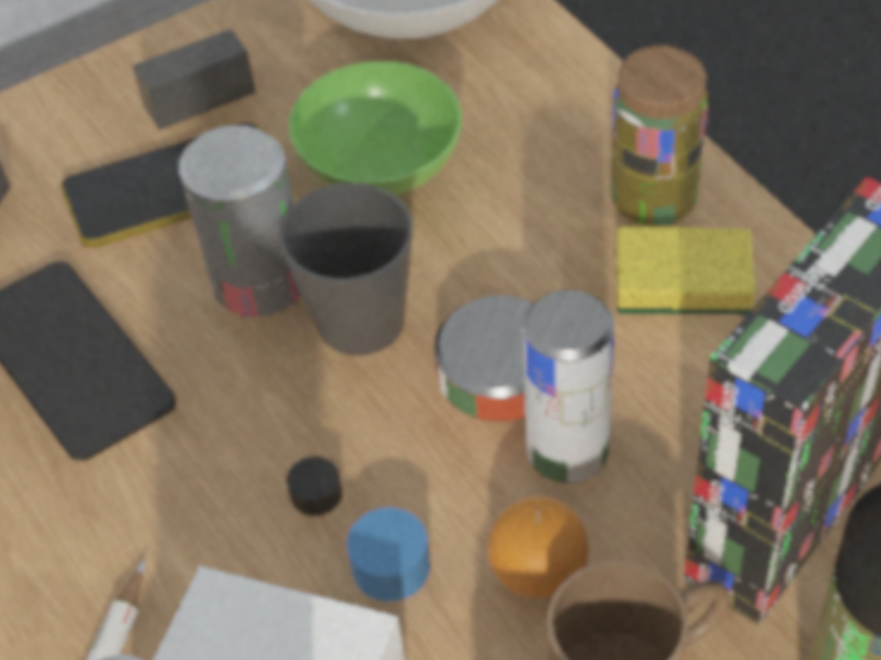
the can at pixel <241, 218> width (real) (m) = 0.06
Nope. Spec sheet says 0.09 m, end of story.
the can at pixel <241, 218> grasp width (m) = 0.09
